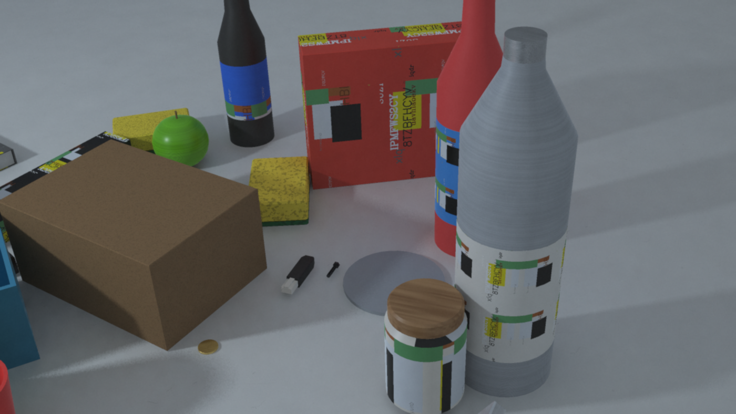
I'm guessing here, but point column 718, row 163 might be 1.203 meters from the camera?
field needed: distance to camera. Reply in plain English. The distance between the lens and point column 718, row 163 is 1.039 meters.
